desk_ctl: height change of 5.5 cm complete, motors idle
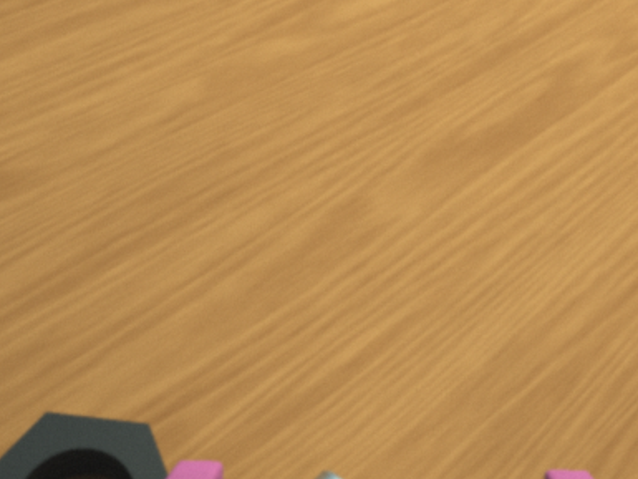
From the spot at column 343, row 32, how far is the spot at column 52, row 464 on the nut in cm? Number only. 17.9
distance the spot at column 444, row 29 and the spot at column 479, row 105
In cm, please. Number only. 3.8
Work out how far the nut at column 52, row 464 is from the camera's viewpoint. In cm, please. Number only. 18.5
